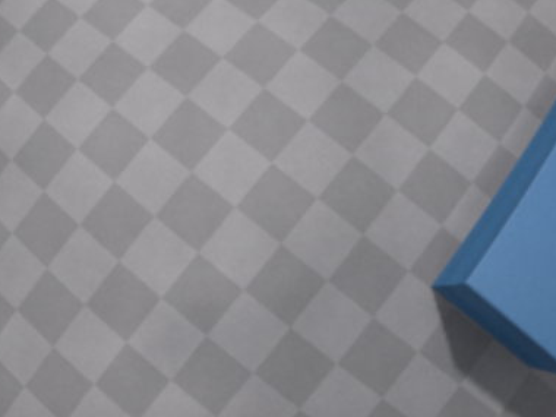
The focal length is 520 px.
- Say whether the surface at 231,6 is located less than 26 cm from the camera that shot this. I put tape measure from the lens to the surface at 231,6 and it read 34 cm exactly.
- No.
